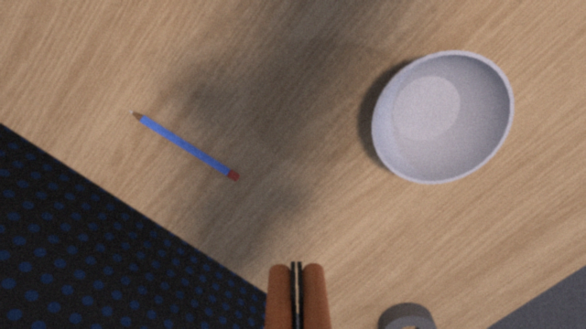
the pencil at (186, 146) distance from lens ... 32 centimeters.
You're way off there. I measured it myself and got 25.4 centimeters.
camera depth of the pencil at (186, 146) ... 25.4 centimeters.
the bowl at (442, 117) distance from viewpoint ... 24.6 centimeters.
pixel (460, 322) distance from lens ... 33.3 centimeters.
